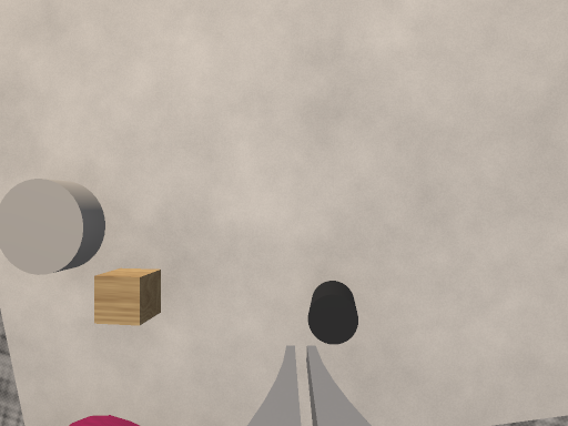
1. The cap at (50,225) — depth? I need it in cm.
about 20.6 cm
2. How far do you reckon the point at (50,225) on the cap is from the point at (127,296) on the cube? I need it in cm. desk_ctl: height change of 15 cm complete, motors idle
about 5.8 cm
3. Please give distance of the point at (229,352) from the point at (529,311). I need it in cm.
about 15.9 cm
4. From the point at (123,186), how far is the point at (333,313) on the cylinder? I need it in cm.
about 13.8 cm
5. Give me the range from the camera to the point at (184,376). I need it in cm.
about 21.9 cm
